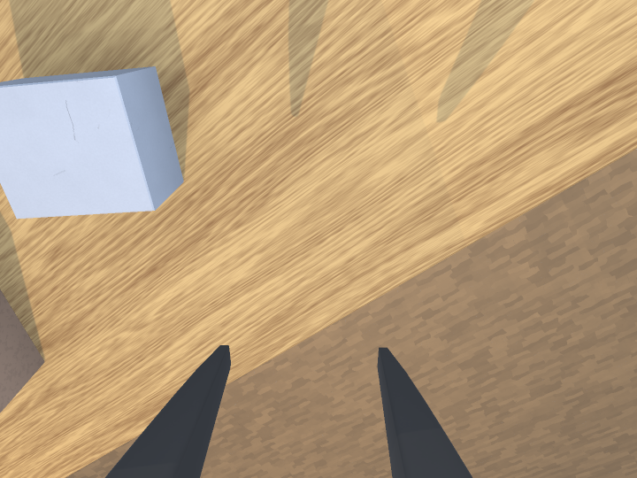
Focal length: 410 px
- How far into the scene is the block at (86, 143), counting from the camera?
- about 178mm
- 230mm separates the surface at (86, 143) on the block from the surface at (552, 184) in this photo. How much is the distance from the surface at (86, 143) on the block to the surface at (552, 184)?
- 230mm
